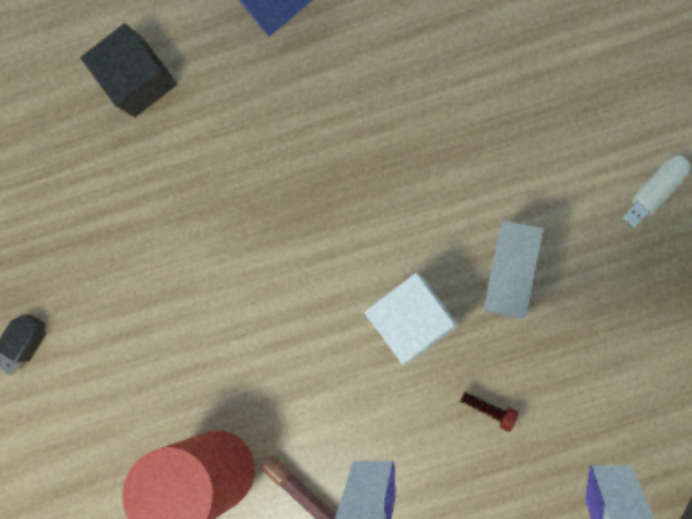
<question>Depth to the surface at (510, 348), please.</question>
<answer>I'd estimate 262 mm.</answer>
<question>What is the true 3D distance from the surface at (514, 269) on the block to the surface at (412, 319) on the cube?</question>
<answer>Estimated: 57 mm.</answer>
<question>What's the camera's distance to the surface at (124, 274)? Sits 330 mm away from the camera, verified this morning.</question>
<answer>It's 330 mm away.</answer>
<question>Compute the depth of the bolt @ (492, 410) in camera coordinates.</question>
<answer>The camera is 249 mm from the bolt @ (492, 410).</answer>
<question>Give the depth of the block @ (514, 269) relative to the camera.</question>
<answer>It's 239 mm away.</answer>
